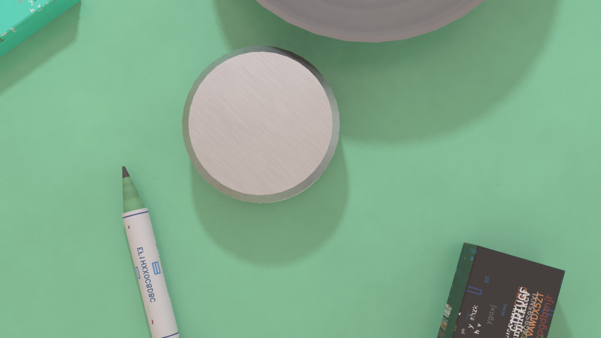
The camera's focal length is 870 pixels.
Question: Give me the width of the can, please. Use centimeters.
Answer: 8.4

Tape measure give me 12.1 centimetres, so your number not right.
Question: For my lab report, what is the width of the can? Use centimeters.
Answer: 12.1

